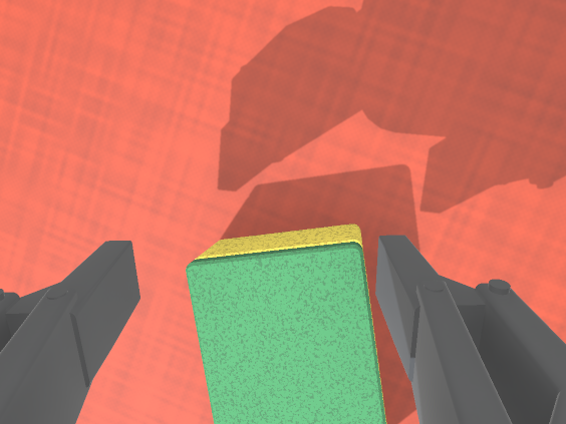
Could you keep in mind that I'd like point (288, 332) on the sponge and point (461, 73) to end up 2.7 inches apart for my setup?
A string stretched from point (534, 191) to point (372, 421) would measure 4 inches.
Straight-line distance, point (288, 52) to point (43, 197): 5 inches.
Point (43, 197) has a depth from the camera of 7.6 inches.
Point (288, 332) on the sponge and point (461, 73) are 4.5 inches apart.
